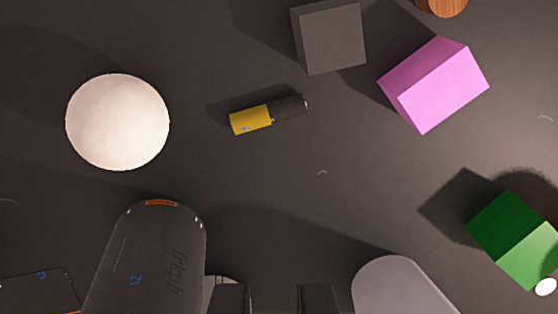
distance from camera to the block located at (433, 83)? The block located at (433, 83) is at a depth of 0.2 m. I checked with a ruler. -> 0.2 m
